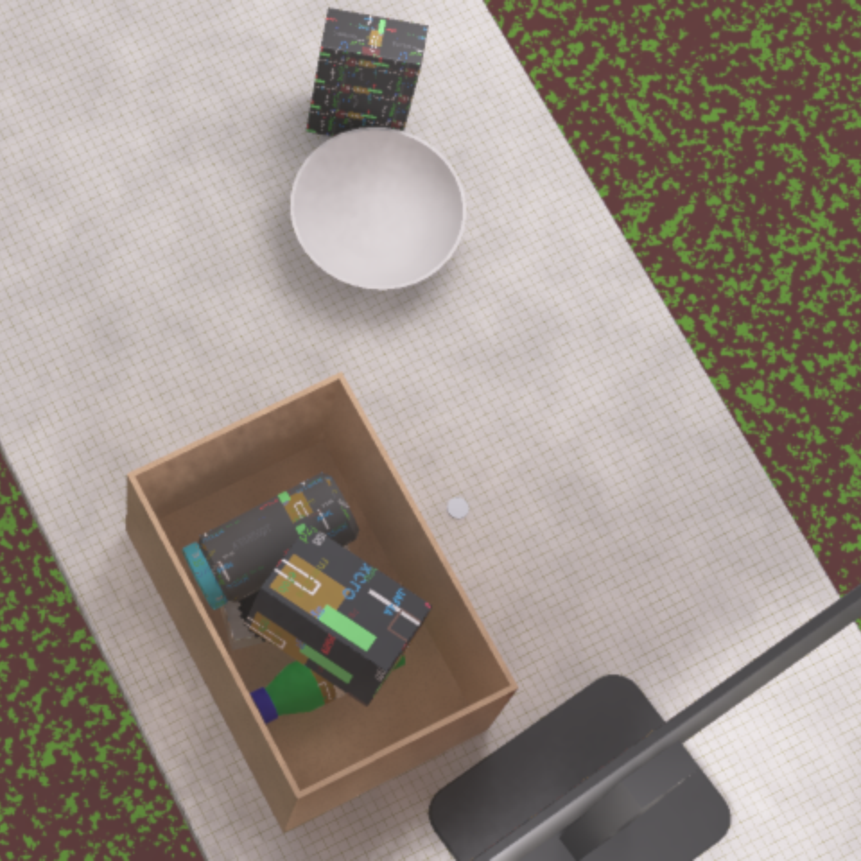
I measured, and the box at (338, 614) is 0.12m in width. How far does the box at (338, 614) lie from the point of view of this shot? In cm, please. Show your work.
True size = 12.0 cm (as stated)
Opposite edges: (273, 572), (401, 657)
Size in pixels = sqrt((401 - 273)^2 + (657 - 572)^2) = 154 px
Focal length: about 2470 px
Distance = focal length * true size / size in pixels = 2470 * 12.0 / 154 = 192.5 cm
